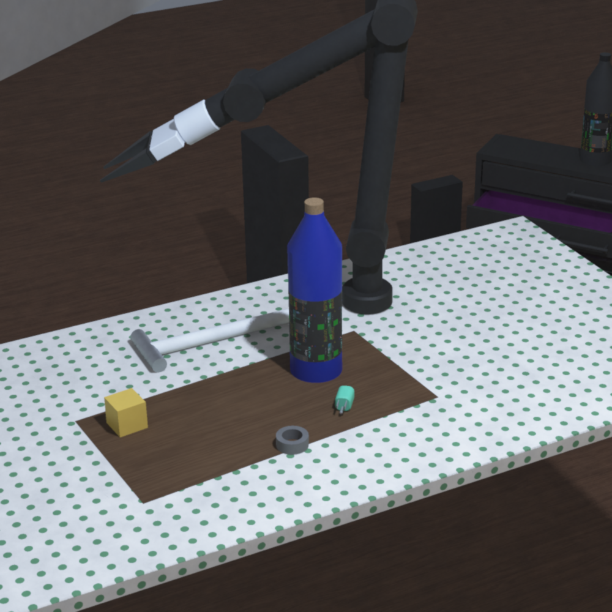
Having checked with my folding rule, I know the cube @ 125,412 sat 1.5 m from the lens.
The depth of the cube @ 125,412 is 1.5 m.
